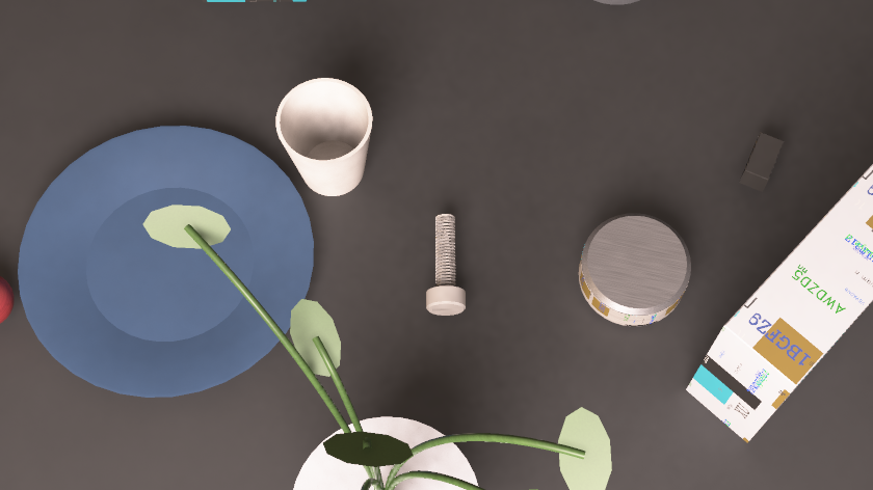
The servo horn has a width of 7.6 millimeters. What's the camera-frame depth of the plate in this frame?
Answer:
1051 millimeters
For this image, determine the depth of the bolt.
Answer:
1047 millimeters
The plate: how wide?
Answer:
226 millimeters
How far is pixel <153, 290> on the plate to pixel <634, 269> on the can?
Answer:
374 millimeters
